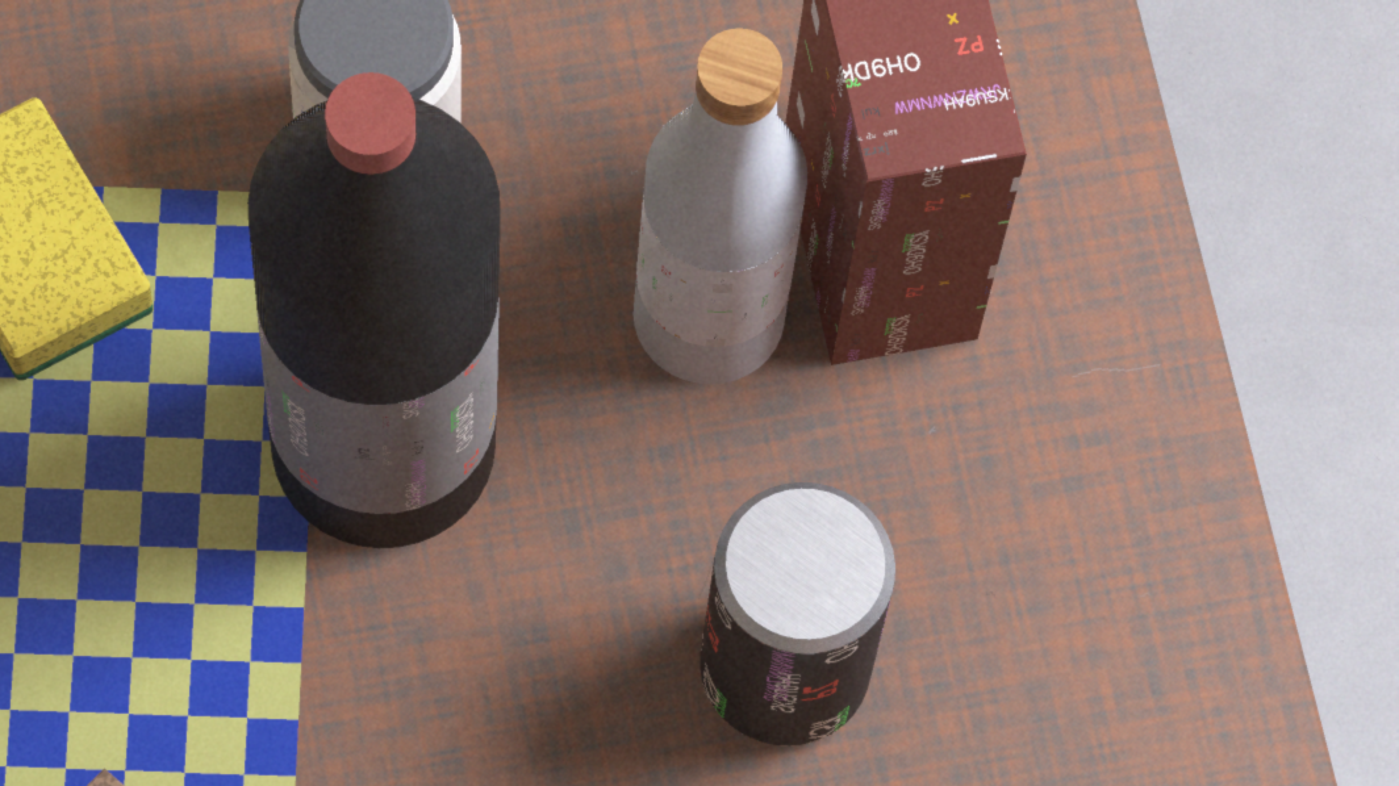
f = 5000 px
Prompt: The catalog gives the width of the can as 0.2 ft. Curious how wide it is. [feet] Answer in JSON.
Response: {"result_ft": 0.2}

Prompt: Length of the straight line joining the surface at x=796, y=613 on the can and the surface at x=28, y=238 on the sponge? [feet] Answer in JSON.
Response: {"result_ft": 1.1}

